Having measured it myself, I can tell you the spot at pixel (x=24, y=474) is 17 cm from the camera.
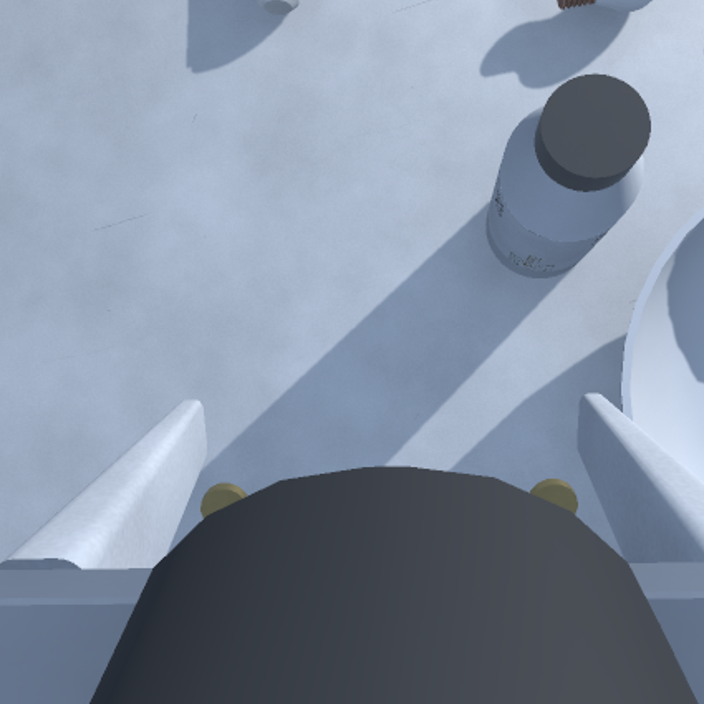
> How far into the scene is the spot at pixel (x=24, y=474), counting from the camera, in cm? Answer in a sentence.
Seen from the camera, the spot at pixel (x=24, y=474) lies at a depth of 17 cm.
